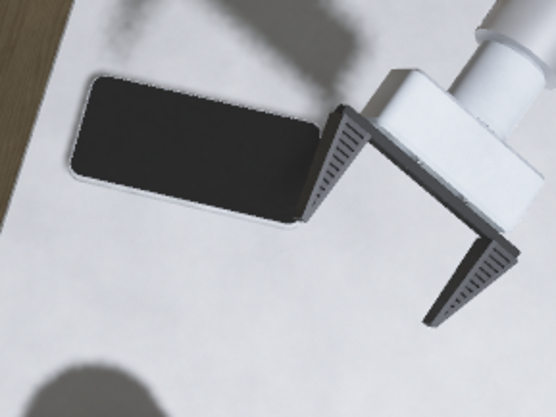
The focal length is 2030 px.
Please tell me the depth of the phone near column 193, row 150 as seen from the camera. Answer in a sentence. The camera depth at the phone near column 193, row 150 is 51.7 inches.
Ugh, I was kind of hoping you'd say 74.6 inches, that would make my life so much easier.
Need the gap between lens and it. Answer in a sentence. The phone near column 193, row 150 sits 51.7 inches from the camera.
